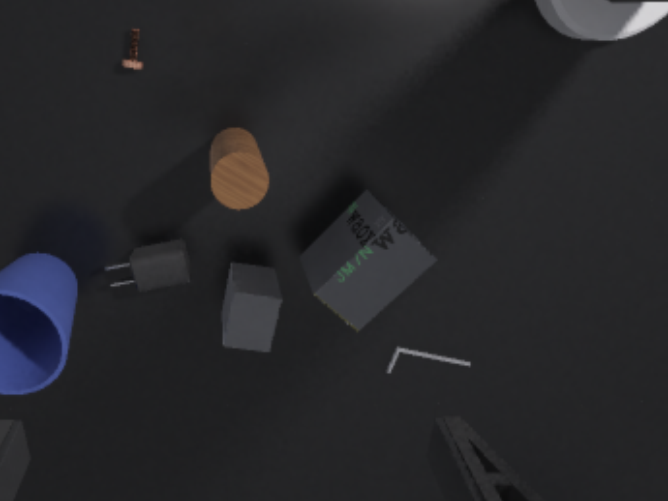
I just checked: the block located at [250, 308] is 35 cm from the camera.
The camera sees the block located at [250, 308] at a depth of 35 cm.
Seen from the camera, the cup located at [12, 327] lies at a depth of 34 cm.
